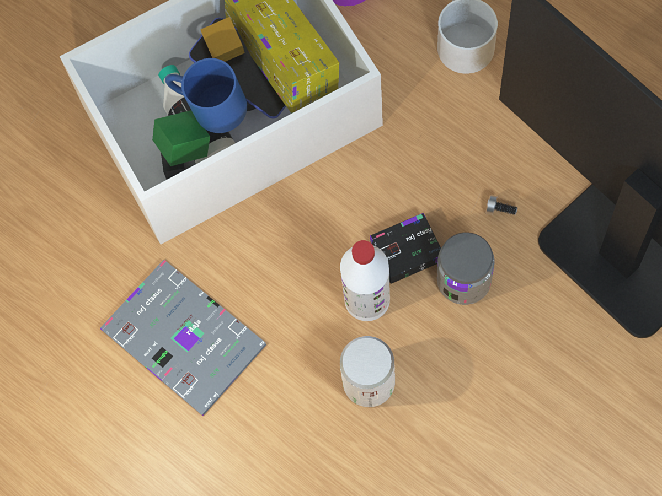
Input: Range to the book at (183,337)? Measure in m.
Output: 2.12 meters
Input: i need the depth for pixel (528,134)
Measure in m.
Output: 2.21 meters
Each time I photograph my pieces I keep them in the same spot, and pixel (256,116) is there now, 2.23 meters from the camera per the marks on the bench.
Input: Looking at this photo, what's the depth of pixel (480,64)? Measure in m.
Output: 2.22 meters
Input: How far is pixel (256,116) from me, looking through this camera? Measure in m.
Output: 2.23 meters
